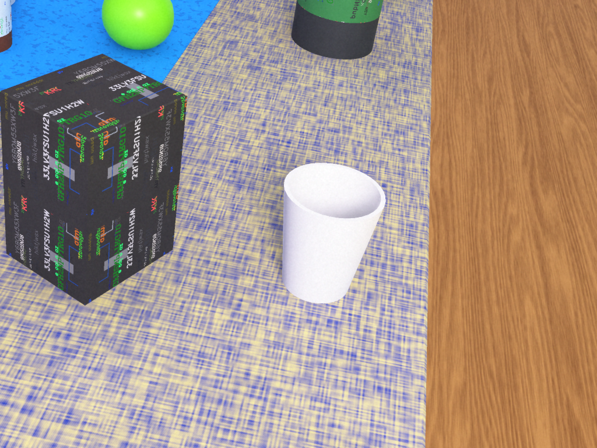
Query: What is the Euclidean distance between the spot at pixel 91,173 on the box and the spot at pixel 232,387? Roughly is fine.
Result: 15 cm
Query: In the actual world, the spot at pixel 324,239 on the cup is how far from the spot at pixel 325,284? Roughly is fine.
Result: 4 cm
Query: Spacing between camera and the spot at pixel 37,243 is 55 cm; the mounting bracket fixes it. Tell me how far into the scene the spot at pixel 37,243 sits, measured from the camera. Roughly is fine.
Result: 55 cm
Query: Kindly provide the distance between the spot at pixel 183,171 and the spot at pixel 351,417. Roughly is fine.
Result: 27 cm
